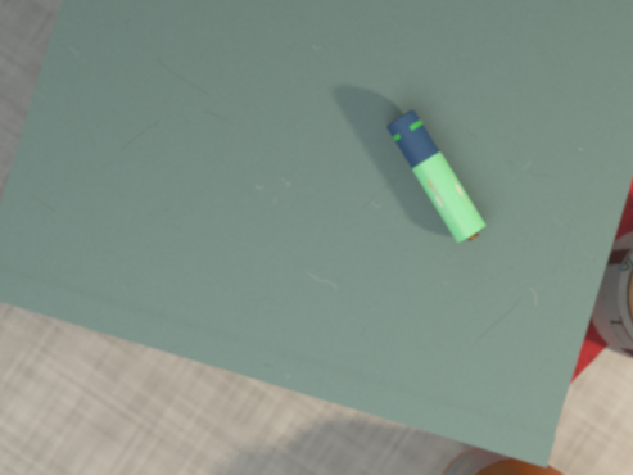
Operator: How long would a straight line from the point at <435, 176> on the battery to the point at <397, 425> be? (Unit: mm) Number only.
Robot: 497
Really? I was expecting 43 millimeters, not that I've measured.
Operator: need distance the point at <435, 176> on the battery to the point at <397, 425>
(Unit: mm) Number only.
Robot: 497
